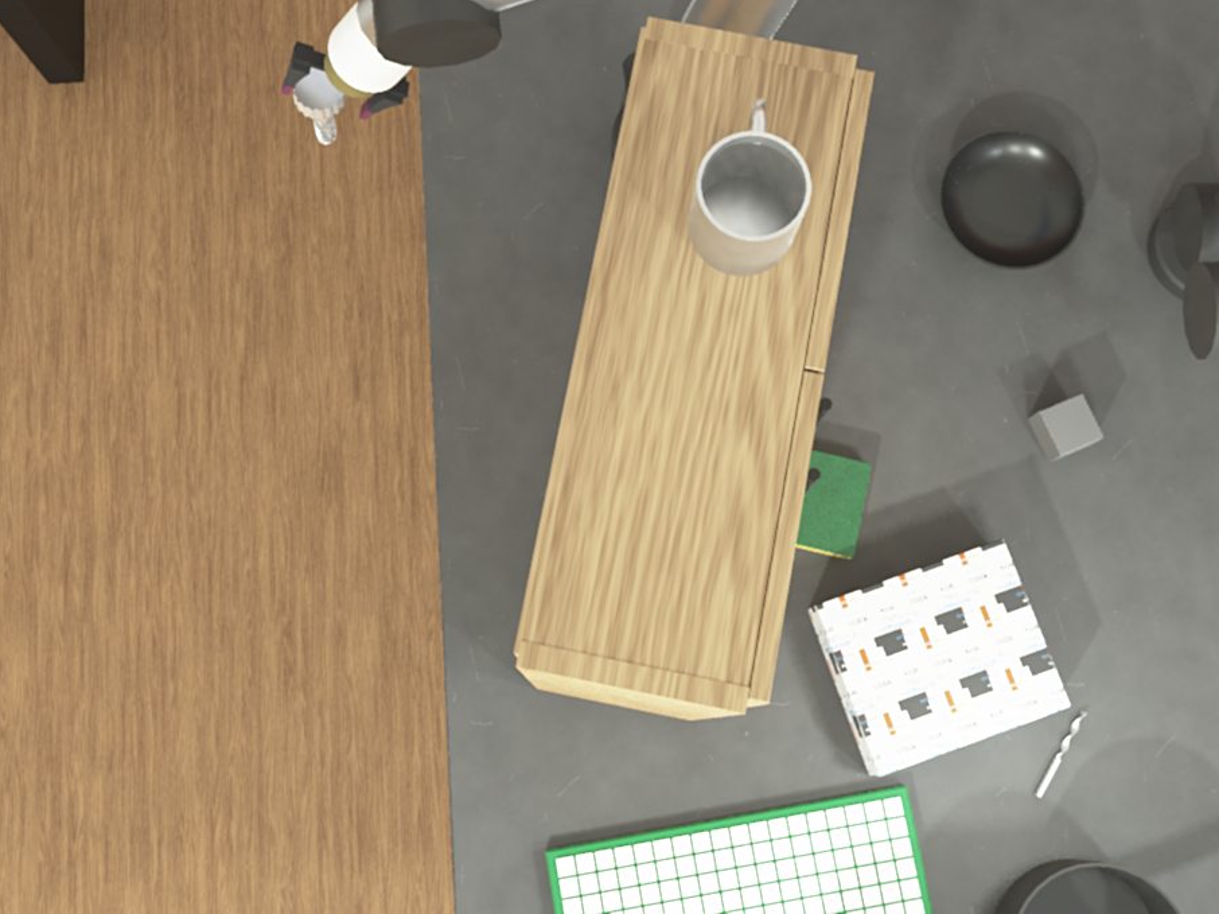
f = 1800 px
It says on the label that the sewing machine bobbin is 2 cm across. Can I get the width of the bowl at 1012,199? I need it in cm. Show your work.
Depth ≈ 191.2 cm
Endpoints: (938, 199), (1085, 199)
Apparent size = 1085 − 938 = 147 px
Actual size = depth × apparent size ÷ focal length = 191.2 × 147 ÷ 1800 = 15.6 cm
